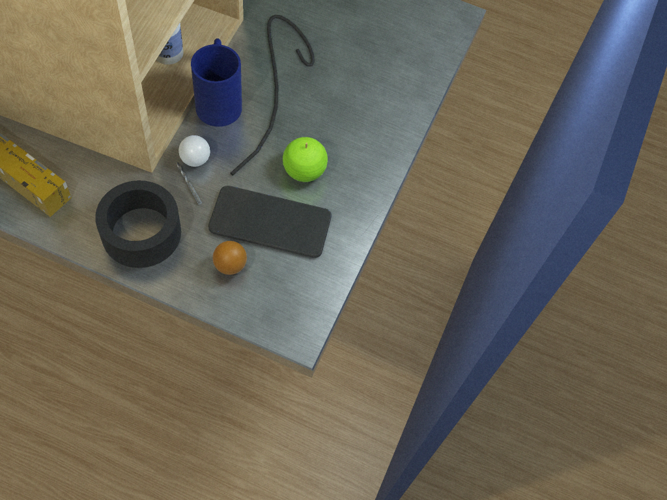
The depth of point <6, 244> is 76 inches.
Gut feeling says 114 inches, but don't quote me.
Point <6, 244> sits 76 inches from the camera.
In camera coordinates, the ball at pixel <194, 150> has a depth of 45 inches.
